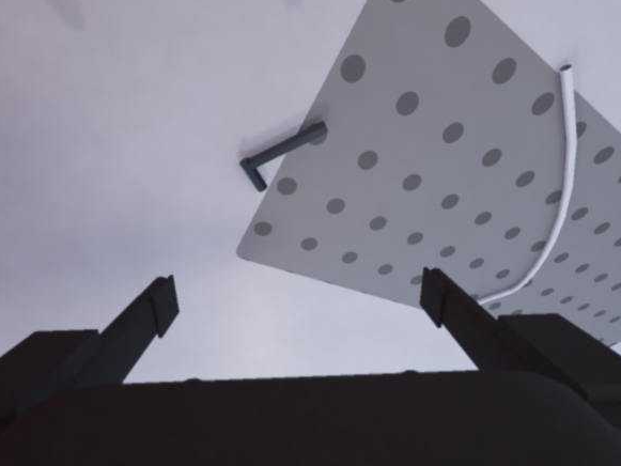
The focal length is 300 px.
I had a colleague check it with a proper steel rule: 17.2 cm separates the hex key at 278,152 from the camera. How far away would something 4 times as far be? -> 68.8 cm
